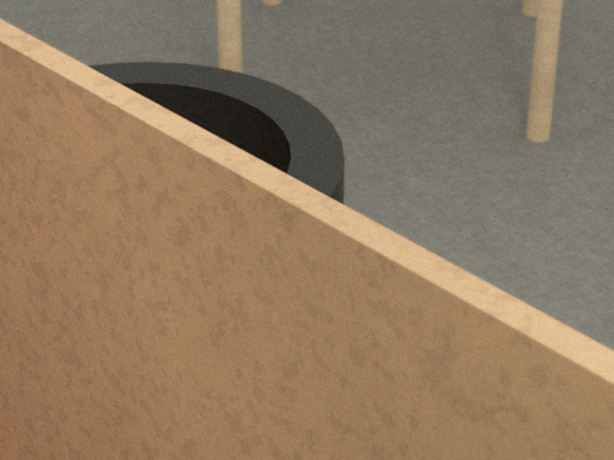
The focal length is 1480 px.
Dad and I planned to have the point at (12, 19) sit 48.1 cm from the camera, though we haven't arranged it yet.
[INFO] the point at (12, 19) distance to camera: 212.3 cm.
